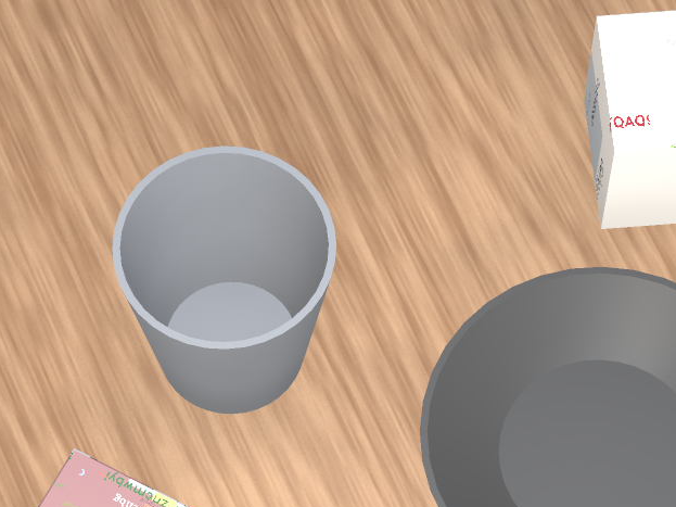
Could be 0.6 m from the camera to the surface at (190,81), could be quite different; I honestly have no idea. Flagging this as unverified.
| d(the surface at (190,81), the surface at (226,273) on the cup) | 0.1 m |
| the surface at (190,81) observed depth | 1.4 m |
